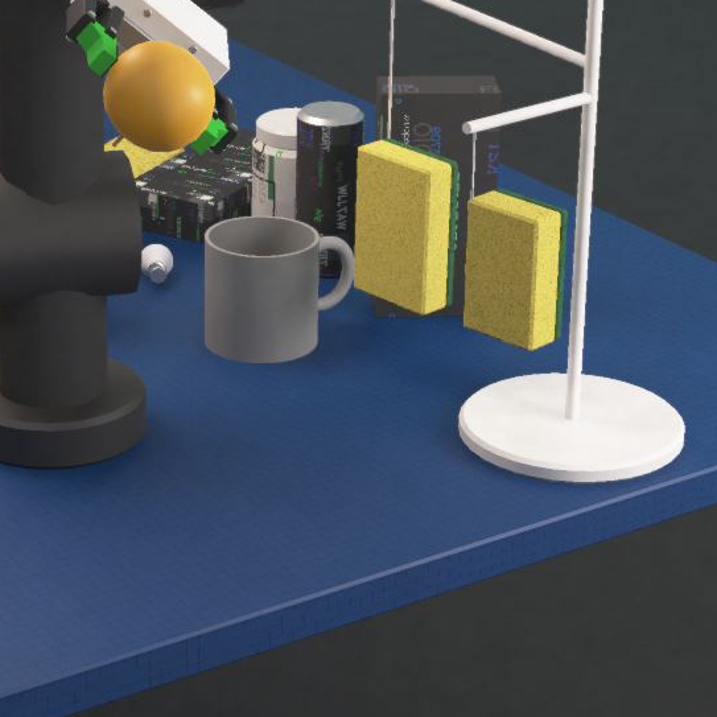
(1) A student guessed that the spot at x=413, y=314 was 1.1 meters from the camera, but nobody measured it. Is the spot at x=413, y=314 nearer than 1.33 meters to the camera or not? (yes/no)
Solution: No
